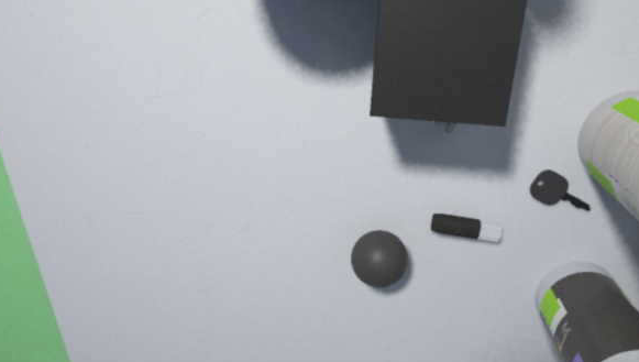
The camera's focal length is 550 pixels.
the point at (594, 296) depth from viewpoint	0.343 m
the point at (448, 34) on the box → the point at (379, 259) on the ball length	0.161 m
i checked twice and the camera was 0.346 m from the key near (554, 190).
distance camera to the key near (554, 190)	0.346 m
